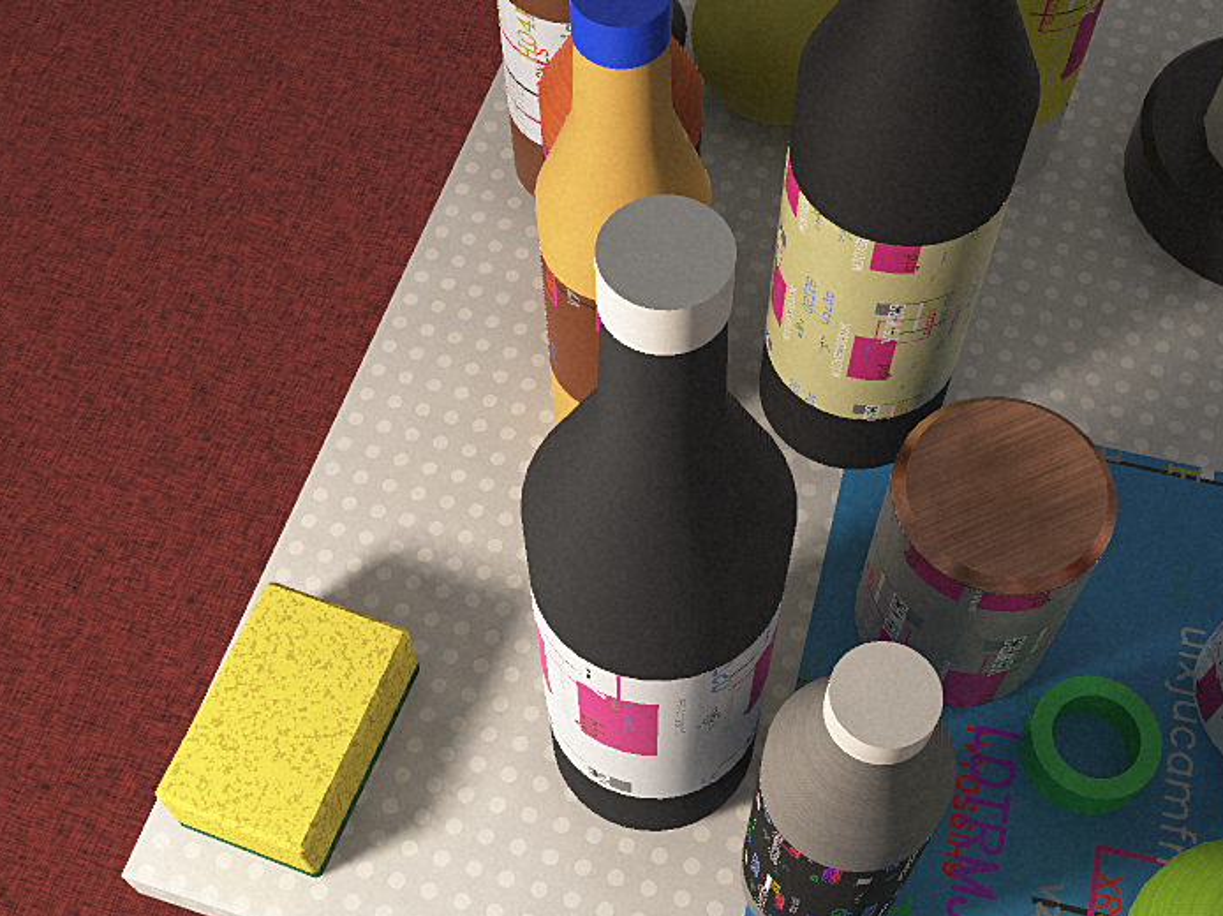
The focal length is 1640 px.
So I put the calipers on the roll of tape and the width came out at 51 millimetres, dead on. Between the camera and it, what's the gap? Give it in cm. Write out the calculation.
True size ≈ 5.1 cm (as stated)
Endpoints: (1036, 705), (1144, 785)
Size in pixels = √((1144 - 1036)² + (785 - 705)²) = 134 px
Distance = focal length · true size / size in pixels = 1640 · 5.1 / 134 = 62.4 cm
